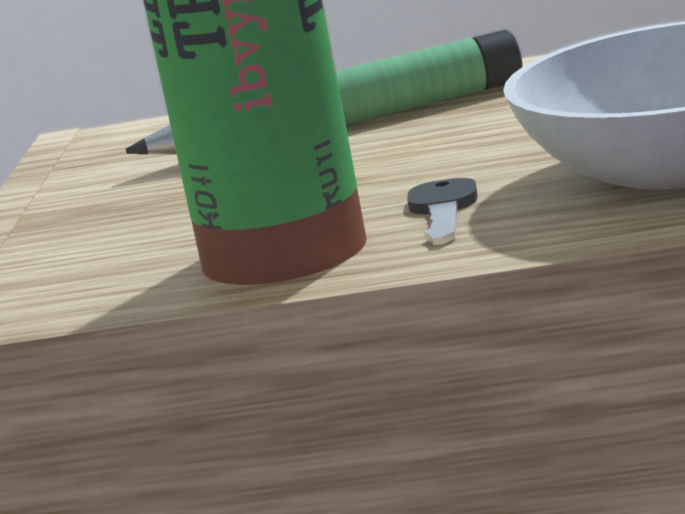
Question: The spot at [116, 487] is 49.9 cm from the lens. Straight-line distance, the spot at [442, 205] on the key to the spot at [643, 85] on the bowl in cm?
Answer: Straight-line distance, the spot at [442, 205] on the key to the spot at [643, 85] on the bowl: 7.4 cm.

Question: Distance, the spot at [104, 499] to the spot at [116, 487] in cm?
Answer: The straight-line distance between the spot at [104, 499] and the spot at [116, 487] is 0.5 cm.

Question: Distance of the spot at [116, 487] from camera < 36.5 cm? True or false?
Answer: False

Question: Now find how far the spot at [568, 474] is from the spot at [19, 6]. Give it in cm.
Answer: Measured point to point, the spot at [19, 6] and the spot at [568, 474] are 365.4 cm apart.

